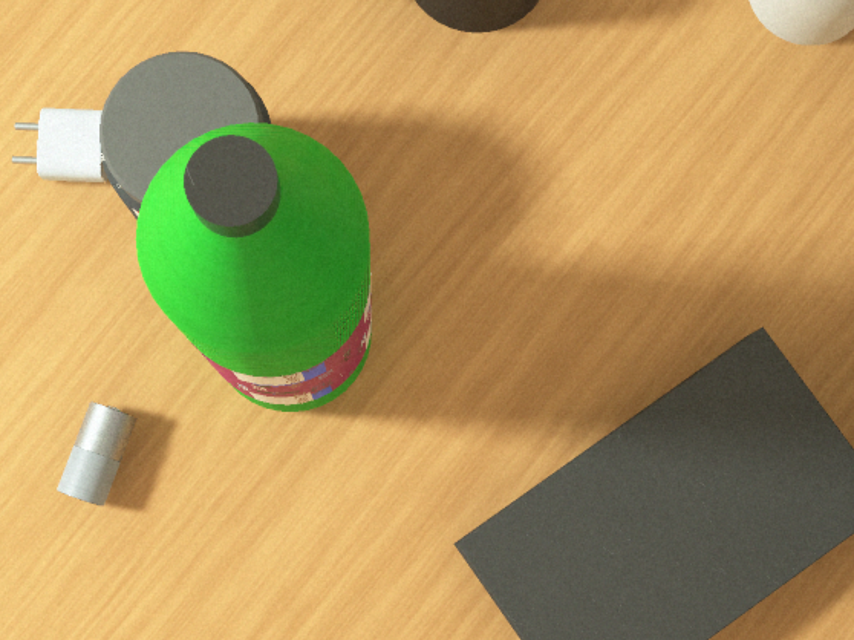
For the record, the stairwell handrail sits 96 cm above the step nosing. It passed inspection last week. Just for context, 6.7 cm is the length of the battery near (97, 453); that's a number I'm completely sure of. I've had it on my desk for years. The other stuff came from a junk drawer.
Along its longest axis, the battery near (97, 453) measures 6.7 cm.
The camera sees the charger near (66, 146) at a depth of 98.2 cm.
